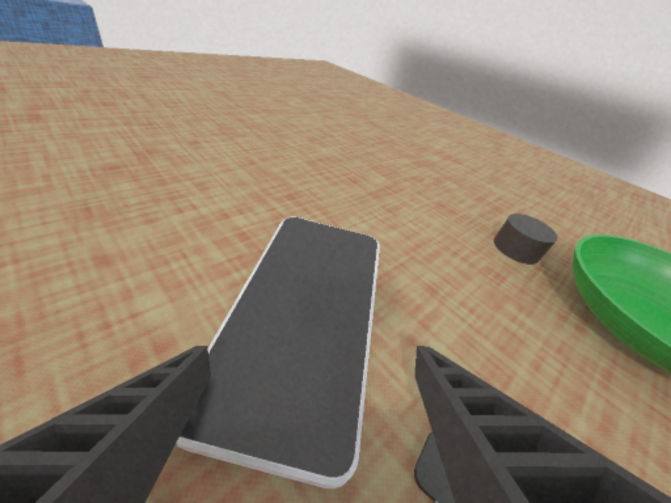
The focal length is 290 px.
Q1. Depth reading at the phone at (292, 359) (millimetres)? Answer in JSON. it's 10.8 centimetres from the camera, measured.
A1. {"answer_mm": 108}

